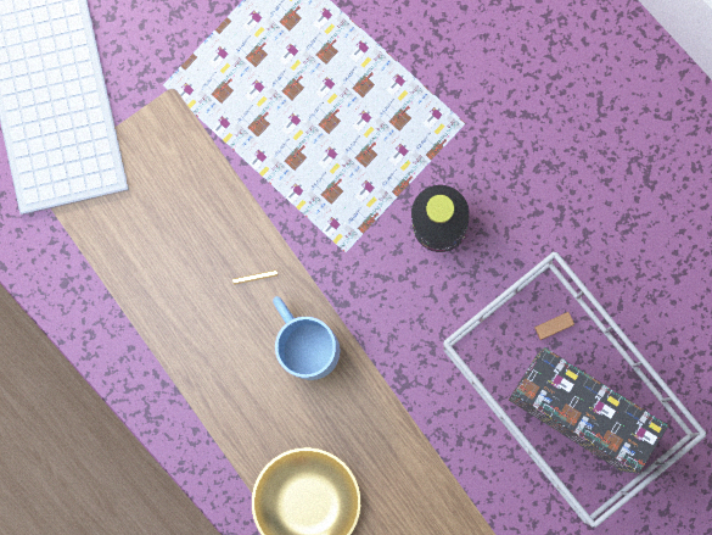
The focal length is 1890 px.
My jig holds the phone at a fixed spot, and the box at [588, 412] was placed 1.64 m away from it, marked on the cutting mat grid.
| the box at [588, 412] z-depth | 1.64 m |
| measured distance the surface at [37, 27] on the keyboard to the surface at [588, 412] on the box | 0.66 m |
